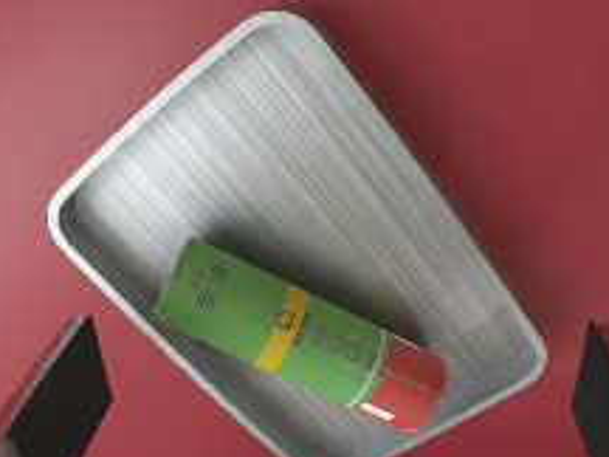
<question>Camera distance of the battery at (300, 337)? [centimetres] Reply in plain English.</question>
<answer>The depth is 14 centimeters.</answer>
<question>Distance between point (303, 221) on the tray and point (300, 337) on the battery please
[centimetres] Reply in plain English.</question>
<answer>My estimate is 3 centimeters.</answer>
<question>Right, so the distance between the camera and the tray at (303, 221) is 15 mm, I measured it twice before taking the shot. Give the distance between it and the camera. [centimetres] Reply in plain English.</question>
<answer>15 mm can't be right. It looks like about 15 centimeters.</answer>
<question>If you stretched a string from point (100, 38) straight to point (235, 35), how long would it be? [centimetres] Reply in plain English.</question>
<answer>Close to 4 centimeters.</answer>
